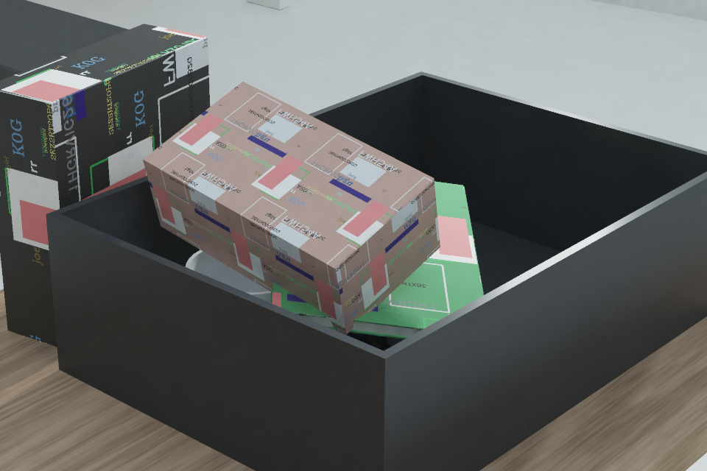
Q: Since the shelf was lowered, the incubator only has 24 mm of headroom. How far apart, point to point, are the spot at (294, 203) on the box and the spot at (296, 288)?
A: 55 mm.
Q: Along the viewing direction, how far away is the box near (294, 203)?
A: 1013 mm.
